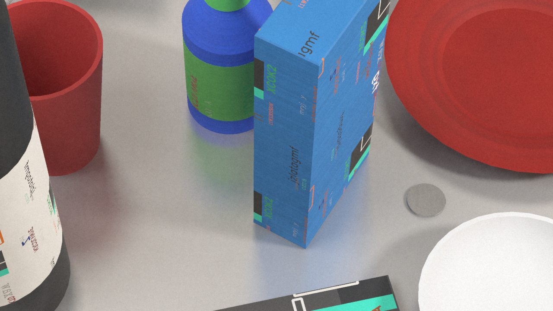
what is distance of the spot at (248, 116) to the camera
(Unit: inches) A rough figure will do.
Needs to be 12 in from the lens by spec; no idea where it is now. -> 32 in
